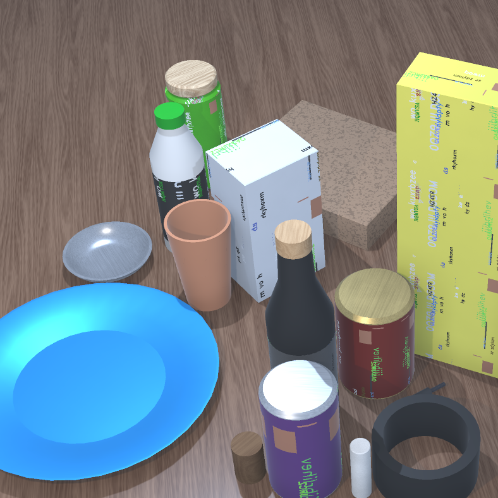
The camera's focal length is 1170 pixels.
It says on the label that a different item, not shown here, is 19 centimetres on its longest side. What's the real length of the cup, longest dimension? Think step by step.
Depth ≈ 119.3 cm
Edges: (196, 199), (199, 309)
Size in the image = √((199 - 196)² + (309 - 199)²) = 110 px
True size = depth × size in the image / focal length = 119.3 × 110 / 1170 = 11.2 cm
